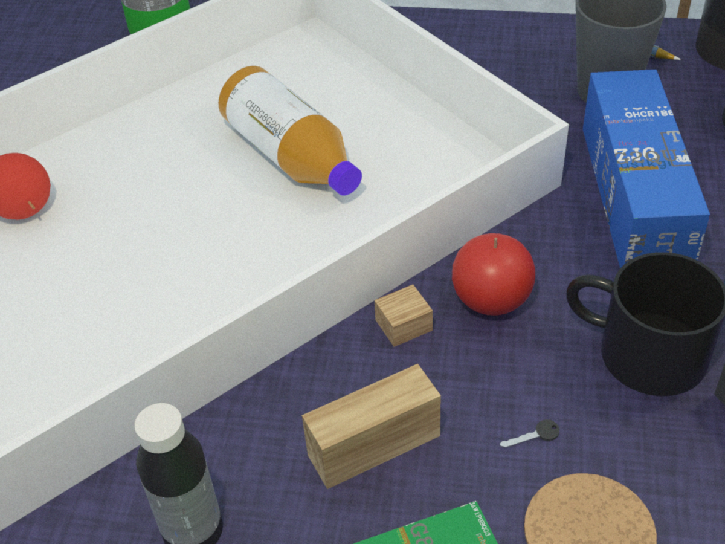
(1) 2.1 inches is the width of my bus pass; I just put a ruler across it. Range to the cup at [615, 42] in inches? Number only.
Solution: 39.6
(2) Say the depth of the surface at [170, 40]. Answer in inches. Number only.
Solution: 43.5
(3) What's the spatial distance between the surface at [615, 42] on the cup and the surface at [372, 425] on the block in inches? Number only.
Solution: 19
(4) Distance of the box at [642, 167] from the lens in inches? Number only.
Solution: 35.8
